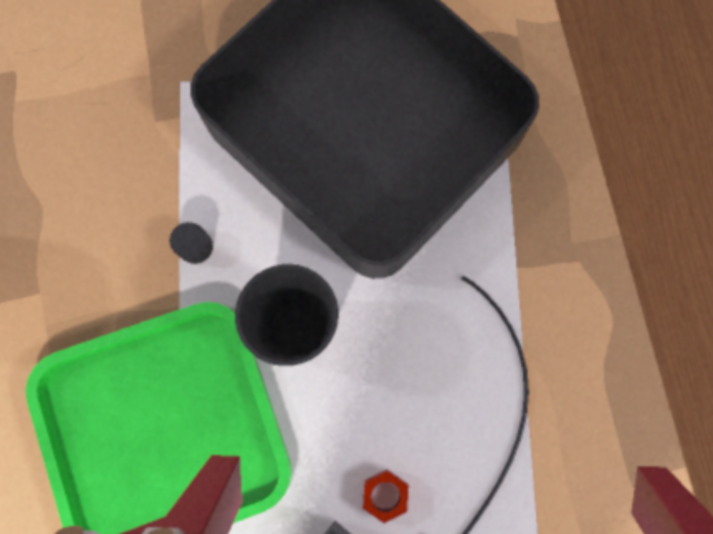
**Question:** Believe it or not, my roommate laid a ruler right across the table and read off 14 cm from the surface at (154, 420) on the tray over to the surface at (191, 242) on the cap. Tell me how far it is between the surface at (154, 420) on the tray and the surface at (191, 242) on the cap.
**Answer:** 14 cm.

